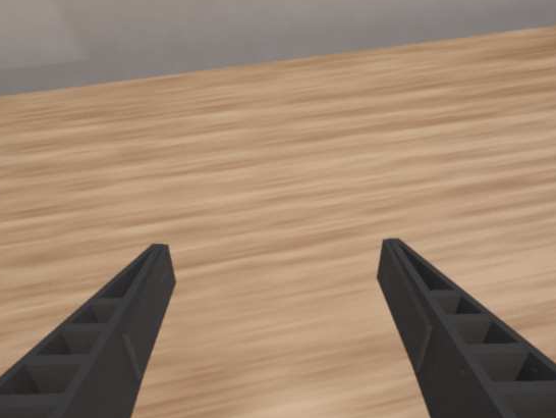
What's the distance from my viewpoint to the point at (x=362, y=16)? 16.3 centimeters
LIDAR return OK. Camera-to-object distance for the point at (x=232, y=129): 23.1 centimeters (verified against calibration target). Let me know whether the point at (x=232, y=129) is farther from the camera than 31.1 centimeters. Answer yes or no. no
